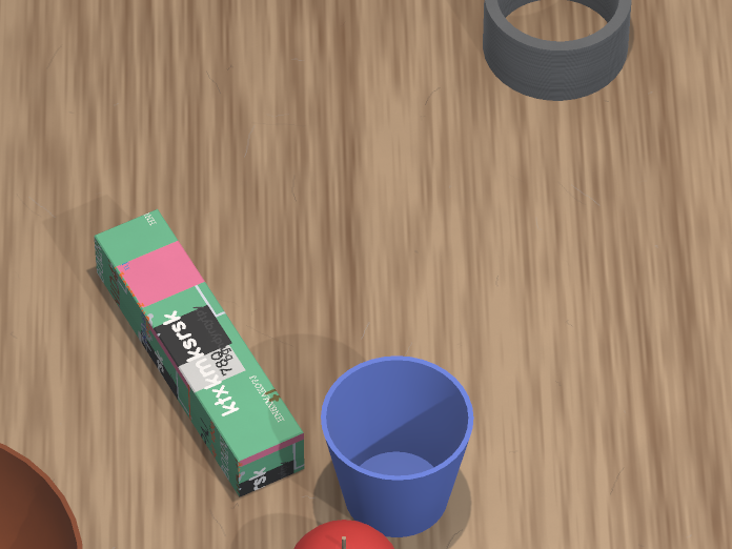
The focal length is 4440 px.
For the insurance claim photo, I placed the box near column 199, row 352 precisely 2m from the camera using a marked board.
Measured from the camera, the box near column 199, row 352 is 2m away.
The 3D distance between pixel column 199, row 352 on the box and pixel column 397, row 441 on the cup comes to 0.1m.
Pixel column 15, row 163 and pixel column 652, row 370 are 0.3m apart.
